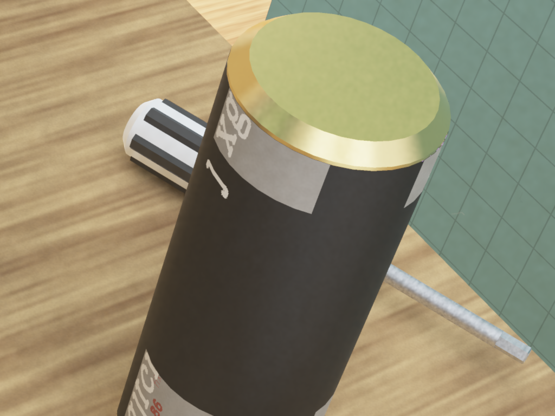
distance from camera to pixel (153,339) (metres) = 0.44
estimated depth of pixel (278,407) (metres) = 0.432
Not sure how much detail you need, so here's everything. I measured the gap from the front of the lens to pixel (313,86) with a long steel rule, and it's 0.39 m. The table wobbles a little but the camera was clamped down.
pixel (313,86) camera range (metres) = 0.39
